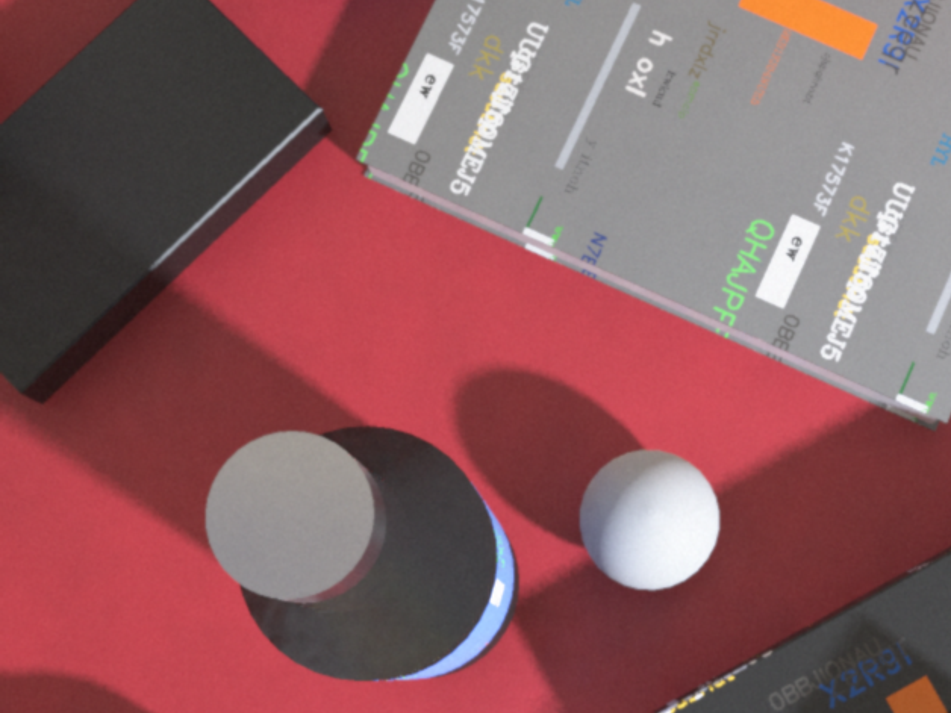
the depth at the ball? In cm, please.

47.9cm

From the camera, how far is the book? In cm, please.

52.1cm

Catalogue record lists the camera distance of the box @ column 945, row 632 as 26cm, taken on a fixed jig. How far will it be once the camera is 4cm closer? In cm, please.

22cm

